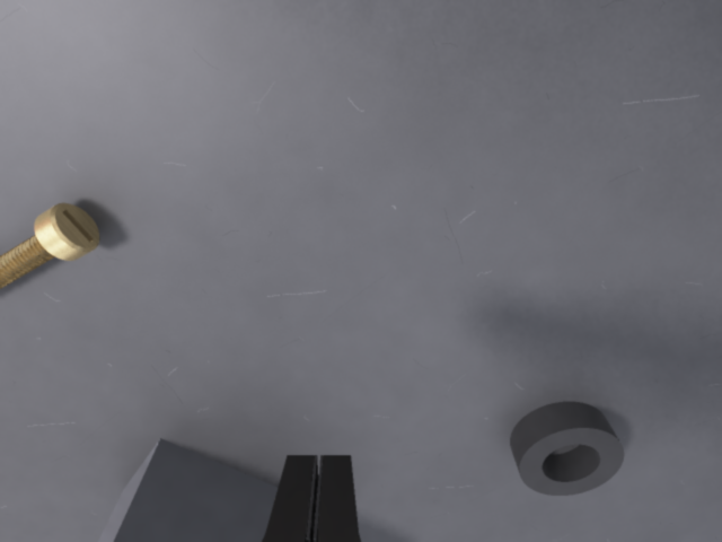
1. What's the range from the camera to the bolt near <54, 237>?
~0.185 meters
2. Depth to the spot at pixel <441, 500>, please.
~0.307 meters
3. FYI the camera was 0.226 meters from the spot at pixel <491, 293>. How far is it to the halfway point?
0.113 meters
